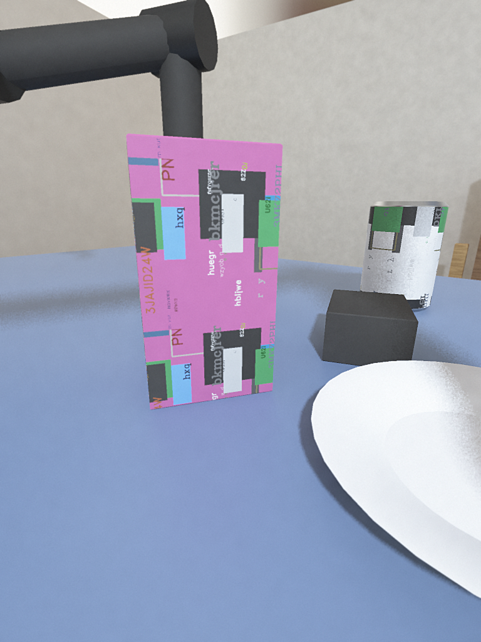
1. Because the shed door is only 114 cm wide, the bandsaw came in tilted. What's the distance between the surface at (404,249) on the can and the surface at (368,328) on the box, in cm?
About 15.4 cm.
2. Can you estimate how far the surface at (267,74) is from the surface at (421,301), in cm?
About 406.1 cm.
